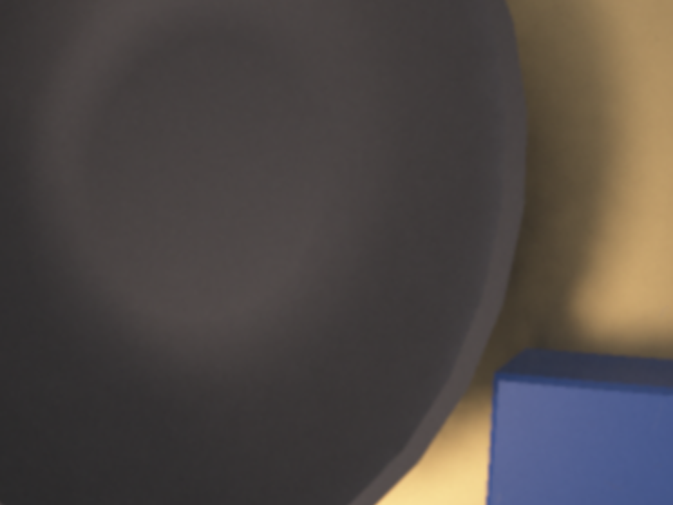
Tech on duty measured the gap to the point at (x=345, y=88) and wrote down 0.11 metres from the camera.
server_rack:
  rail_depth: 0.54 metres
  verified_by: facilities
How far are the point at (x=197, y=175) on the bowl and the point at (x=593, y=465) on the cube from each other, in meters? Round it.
0.07

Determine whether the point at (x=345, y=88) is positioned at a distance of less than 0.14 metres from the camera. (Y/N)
Y.

